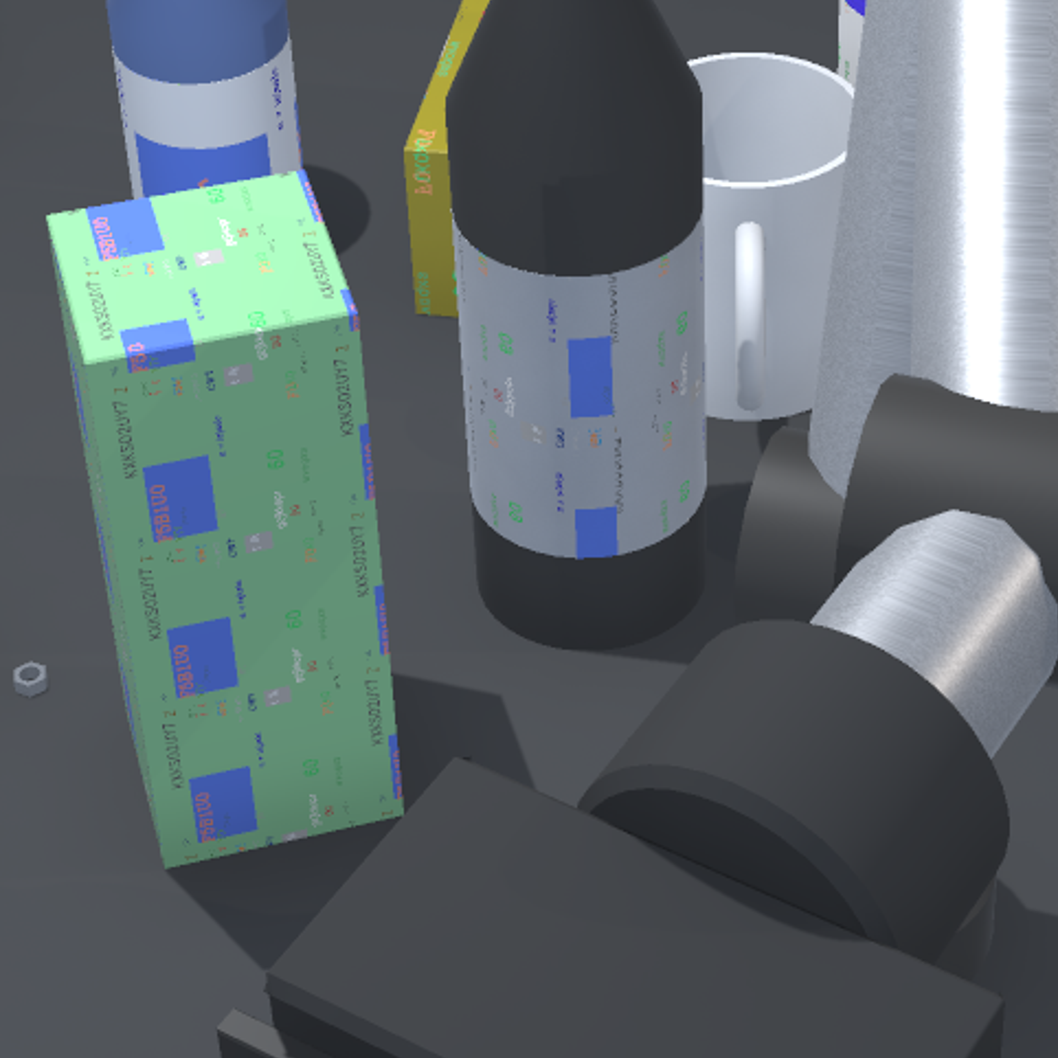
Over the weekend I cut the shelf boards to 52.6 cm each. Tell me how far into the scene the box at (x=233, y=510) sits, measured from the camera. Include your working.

Actual span ≈ 7.6 cm
Edge pixels: (98, 541), (374, 496)
Span in the image = sqrt((374 - 98)^2 + (541 - 496)^2) = 280 px
Focal length ≈ 3300 px
Depth = focal length * actual span / span in the image = 3300 * 7.6 / 280 = 89.6 cm
